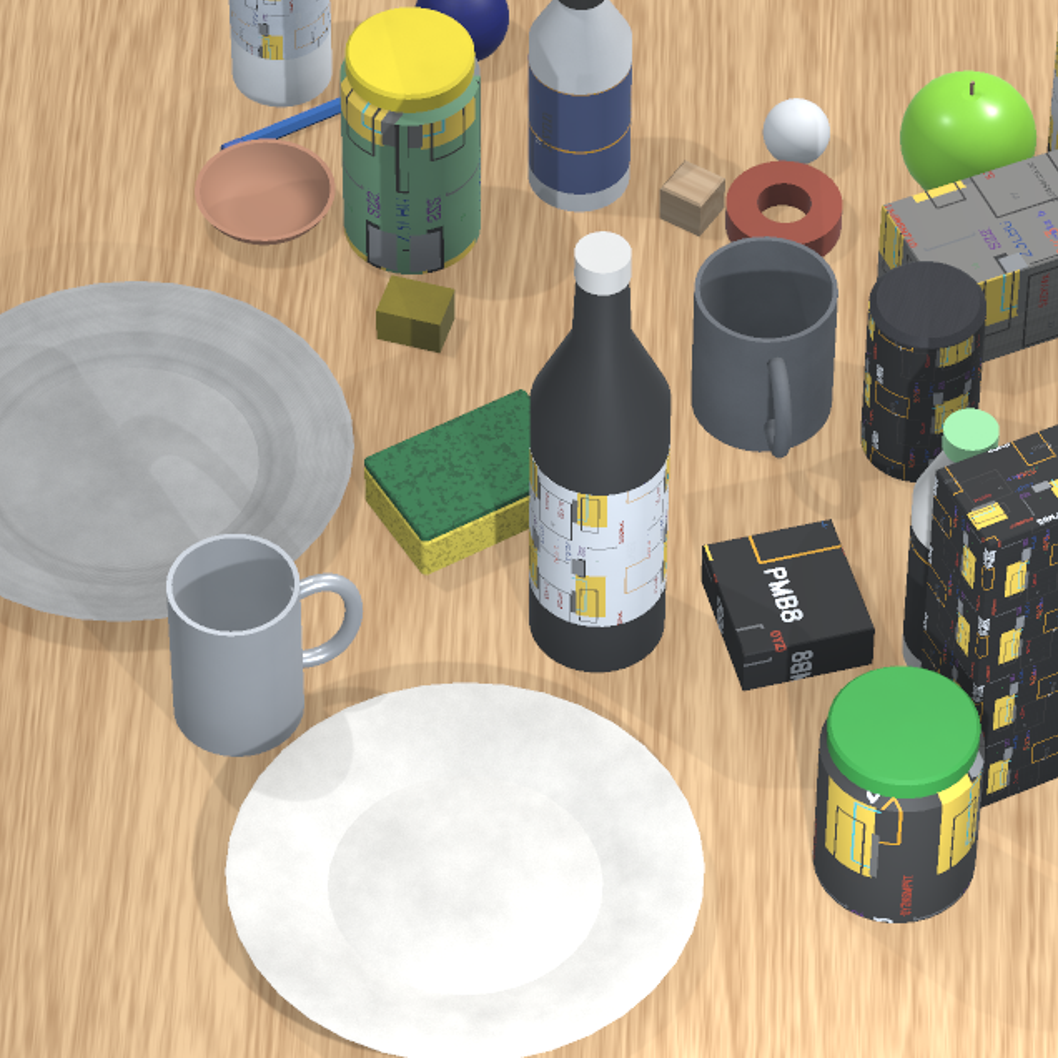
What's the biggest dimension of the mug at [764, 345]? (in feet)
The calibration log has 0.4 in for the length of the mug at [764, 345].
About 0.4 feet, going by the photo. Is 0.4 in a typo?

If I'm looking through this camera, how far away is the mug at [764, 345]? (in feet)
~12 feet.

